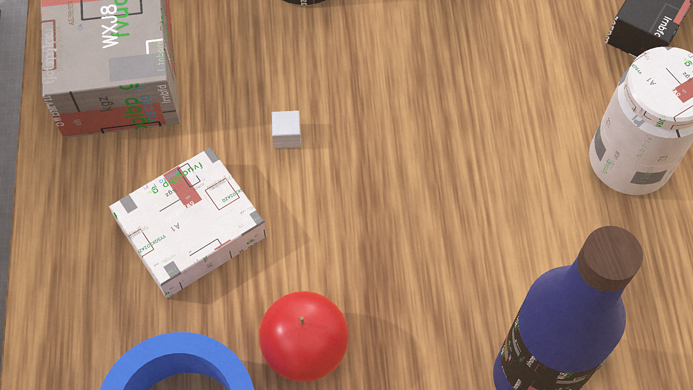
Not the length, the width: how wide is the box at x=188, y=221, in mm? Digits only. 89
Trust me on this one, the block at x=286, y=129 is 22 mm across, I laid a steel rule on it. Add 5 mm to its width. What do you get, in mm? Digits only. 27
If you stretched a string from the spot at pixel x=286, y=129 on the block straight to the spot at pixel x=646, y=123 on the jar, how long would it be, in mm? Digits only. 270
